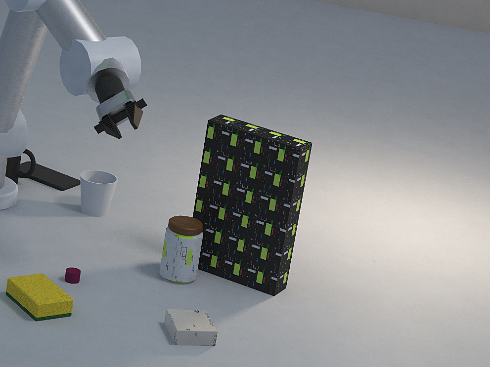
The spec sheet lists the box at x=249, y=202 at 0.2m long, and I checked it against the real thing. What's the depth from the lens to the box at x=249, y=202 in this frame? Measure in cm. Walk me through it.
True size ≈ 20.0 cm (your figure)
Edge pixels: (233, 281), (260, 127)
Size in pixels = √((260 − 233)² + (281 − 127)²) = 156 px
Focal length ≈ 1730 px
Depth = focal length × true size ÷ size in pixels = 1730 × 20.0 ÷ 156 = 221.8 cm
